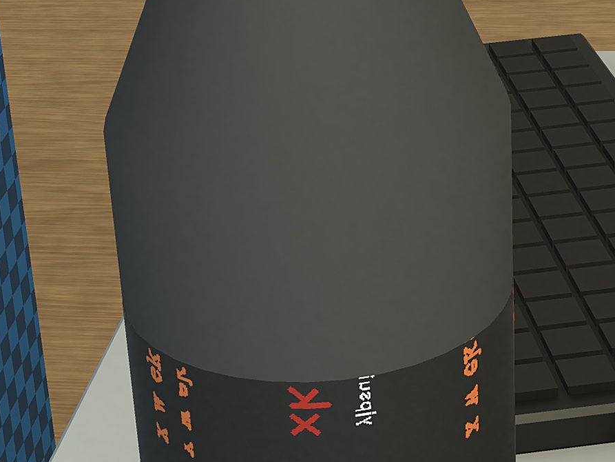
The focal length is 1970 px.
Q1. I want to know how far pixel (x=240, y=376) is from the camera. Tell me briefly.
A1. Pixel (x=240, y=376) sits about 354 millimeters away.

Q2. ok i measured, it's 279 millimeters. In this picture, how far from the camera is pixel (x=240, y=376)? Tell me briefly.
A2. Based on your figure, 279 millimeters.

